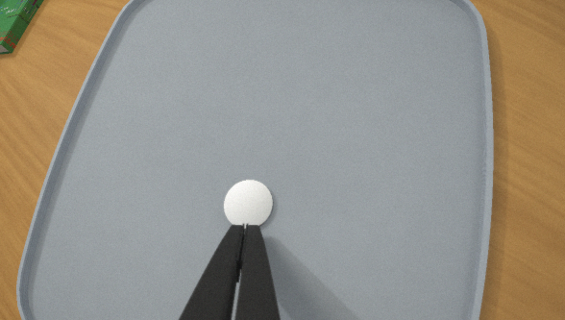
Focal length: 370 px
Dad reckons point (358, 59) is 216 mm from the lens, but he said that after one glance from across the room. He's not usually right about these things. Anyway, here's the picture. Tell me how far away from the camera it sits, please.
192 mm
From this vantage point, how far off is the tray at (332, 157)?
174 mm
